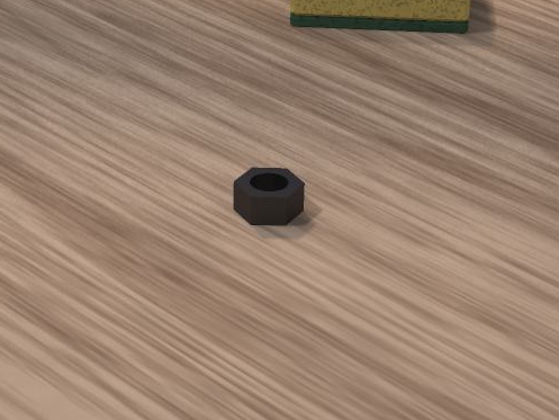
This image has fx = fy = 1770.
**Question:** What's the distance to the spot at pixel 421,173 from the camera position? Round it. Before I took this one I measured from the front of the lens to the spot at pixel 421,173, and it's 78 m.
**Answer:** That 78 m doesn't fit this picture. I'd estimate 78cm.

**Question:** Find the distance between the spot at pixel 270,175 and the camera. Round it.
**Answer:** 75cm

